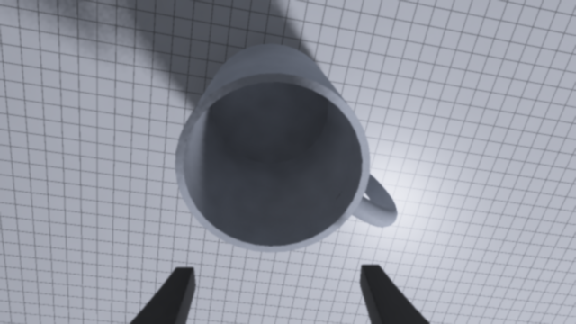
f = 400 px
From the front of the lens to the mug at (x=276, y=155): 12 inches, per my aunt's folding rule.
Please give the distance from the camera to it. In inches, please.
12 inches
